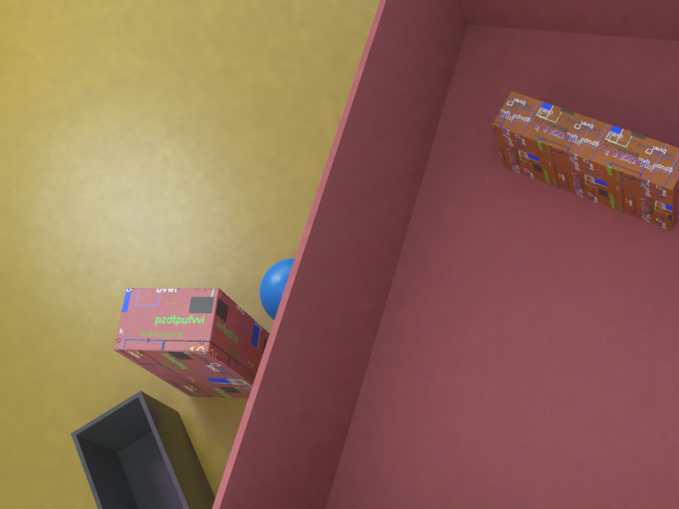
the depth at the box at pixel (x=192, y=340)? Approximately 82.1 cm.
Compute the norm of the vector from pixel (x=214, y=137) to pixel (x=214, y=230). Looks like 11.7 cm.
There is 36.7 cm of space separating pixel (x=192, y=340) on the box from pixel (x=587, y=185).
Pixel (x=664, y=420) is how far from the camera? The depth is 78.3 cm.
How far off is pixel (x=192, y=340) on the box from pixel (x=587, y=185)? I'll go with the given 36.7 cm.
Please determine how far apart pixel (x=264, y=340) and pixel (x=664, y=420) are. Straight line: 34.7 cm.
